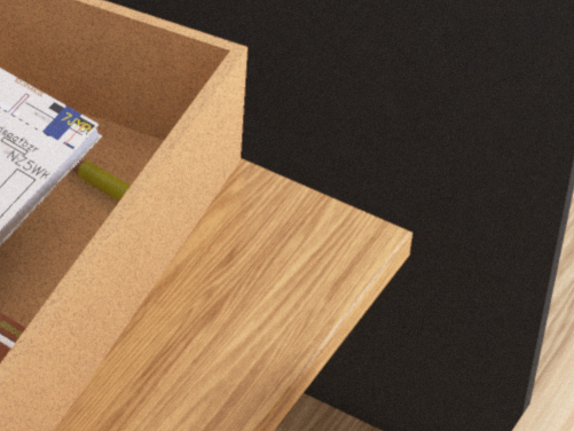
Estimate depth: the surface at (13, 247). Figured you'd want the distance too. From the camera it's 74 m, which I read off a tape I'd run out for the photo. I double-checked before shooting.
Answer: 74 m can't be right. It looks like about 1.69 m.
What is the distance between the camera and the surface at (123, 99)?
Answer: 1.77 m
